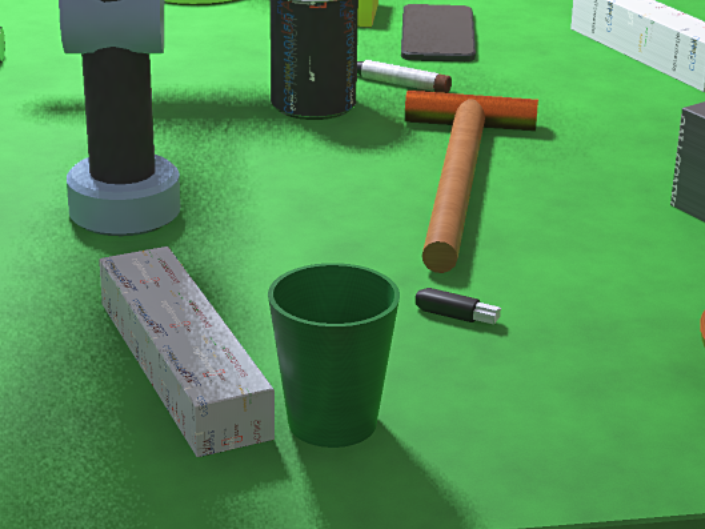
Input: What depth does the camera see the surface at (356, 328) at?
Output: 866 mm
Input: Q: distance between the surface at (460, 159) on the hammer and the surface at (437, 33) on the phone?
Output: 334 mm
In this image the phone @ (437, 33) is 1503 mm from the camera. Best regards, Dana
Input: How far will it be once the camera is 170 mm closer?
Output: 1333 mm
